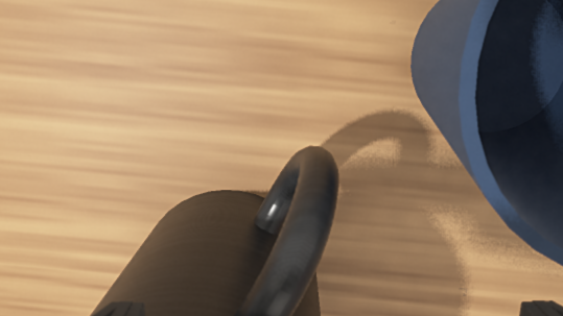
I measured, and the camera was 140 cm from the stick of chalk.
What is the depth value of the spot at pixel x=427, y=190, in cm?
19.7

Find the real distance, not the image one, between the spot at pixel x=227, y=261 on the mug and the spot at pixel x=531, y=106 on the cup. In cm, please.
12.4

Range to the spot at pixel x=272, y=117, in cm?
19.2

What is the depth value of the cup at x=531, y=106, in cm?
18.5

